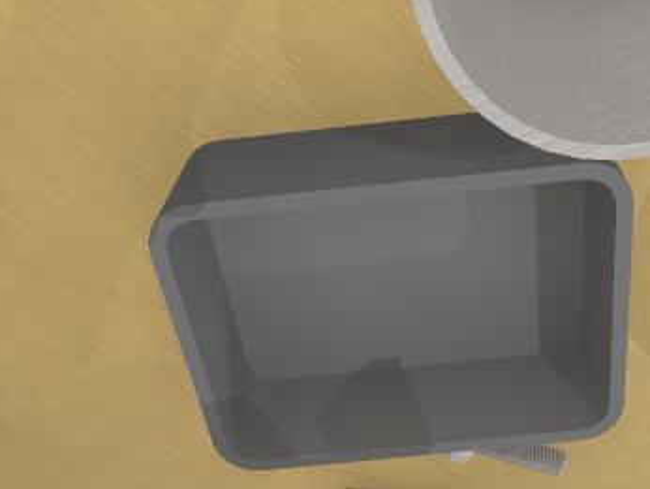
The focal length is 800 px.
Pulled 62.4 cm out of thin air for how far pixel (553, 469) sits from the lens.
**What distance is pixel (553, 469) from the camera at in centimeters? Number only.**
28.8

